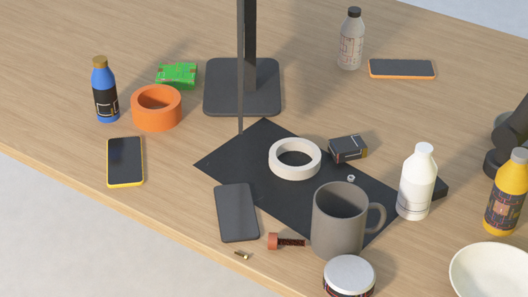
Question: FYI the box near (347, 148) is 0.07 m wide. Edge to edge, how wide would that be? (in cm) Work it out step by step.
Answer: True size = 7.0 cm (given)
So the width is 7.0 cm.
